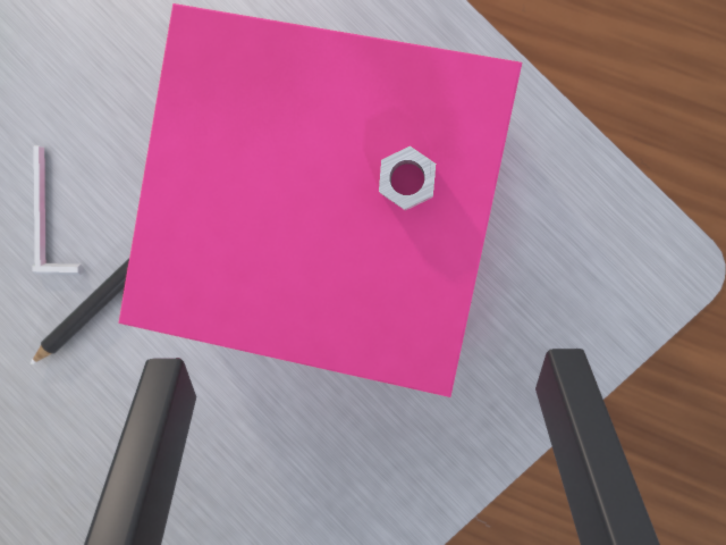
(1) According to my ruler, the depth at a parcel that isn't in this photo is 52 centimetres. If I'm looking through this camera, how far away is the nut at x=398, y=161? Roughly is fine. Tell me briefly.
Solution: 17 centimetres from the camera.
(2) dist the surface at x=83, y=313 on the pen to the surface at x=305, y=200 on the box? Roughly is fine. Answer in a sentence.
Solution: That's roughly 13 centimetres.
